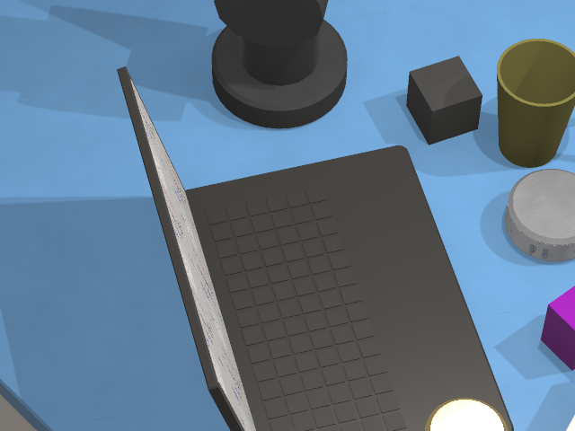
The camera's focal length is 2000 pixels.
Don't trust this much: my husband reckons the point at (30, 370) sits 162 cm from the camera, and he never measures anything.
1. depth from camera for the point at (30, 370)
Around 174 cm.
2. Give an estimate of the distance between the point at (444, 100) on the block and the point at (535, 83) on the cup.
Around 9 cm.
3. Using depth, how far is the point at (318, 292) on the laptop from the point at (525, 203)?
Around 21 cm.
